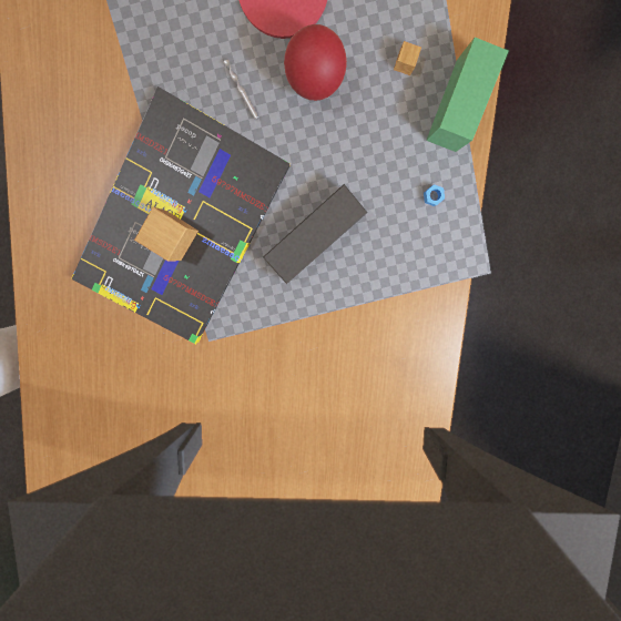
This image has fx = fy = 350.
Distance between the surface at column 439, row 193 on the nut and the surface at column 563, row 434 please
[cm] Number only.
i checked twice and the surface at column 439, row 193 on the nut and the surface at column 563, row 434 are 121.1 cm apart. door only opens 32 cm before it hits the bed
121.1
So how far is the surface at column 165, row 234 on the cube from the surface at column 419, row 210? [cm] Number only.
27.6
